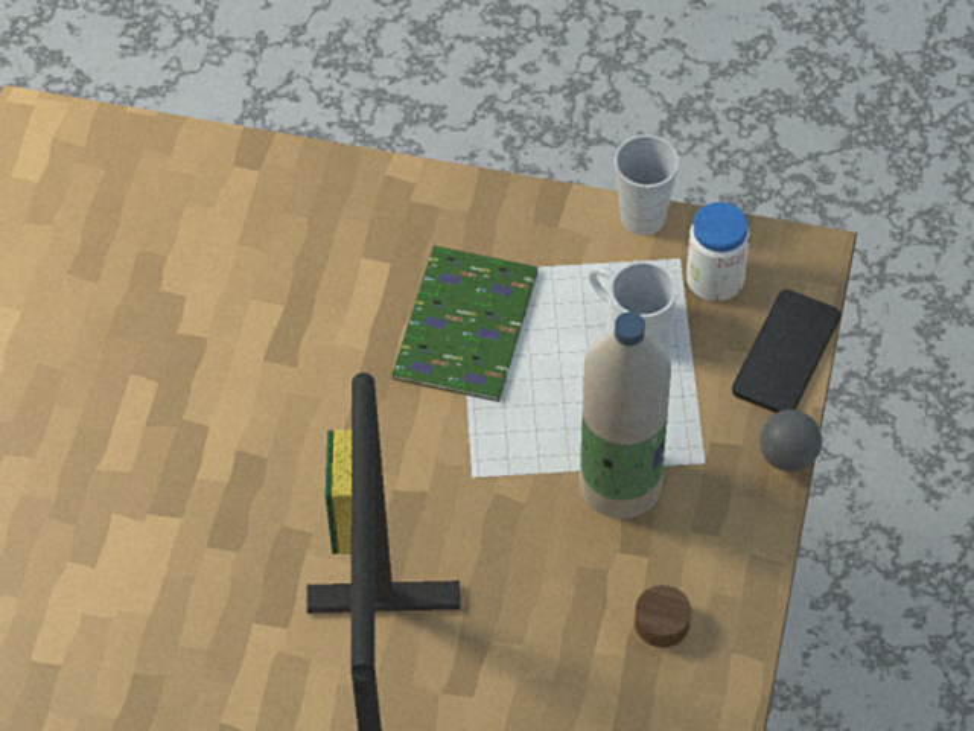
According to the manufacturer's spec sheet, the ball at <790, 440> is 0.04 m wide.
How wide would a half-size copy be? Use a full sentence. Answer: That comes to 0.02 m.
